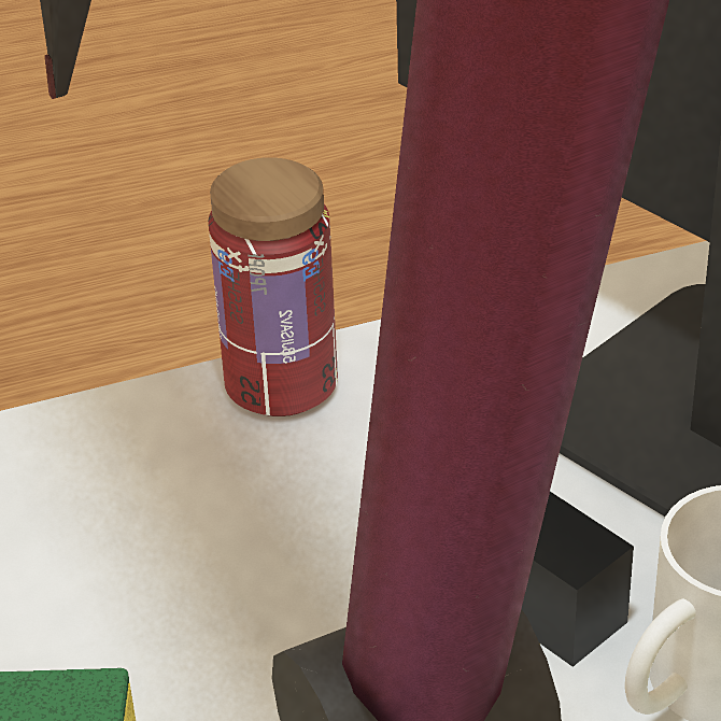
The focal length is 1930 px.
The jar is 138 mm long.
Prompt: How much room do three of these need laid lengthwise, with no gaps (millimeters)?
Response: 414

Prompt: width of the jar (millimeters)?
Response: 59

